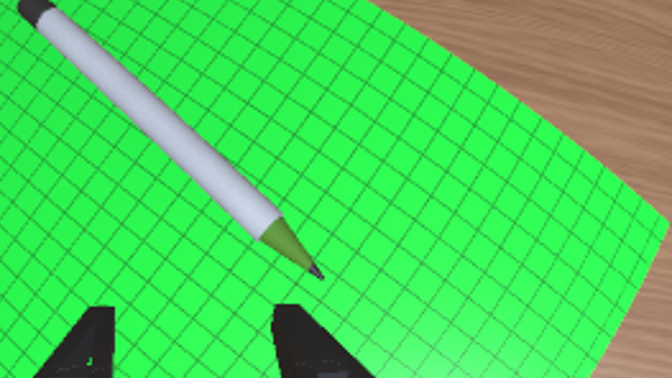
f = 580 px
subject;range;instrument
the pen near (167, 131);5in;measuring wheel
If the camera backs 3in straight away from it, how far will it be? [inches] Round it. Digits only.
8

